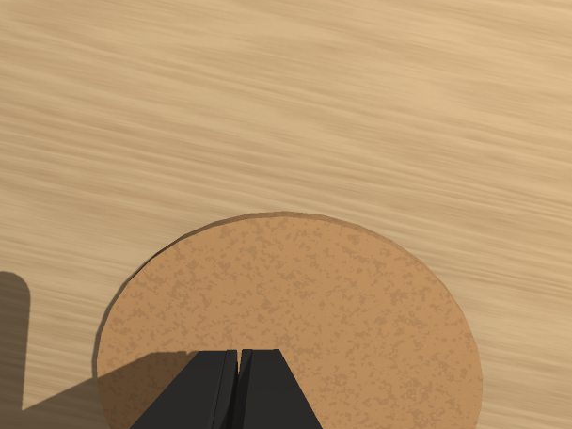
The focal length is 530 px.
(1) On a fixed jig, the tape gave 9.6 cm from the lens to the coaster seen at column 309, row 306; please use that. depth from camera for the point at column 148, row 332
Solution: 10 cm from the camera.
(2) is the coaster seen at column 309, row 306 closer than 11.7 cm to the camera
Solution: yes
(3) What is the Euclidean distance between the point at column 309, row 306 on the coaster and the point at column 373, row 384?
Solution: 2.1 cm
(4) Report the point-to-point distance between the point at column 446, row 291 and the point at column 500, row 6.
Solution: Straight line: 4.7 cm.
